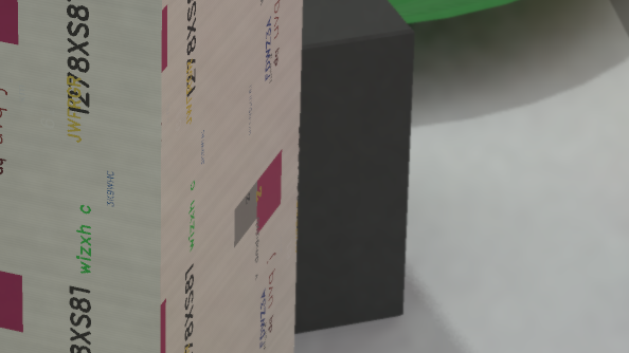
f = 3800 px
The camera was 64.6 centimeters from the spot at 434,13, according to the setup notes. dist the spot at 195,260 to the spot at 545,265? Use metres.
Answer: 0.131 m.
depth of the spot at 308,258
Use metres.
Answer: 0.579 m.
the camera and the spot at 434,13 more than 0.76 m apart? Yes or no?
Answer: No.
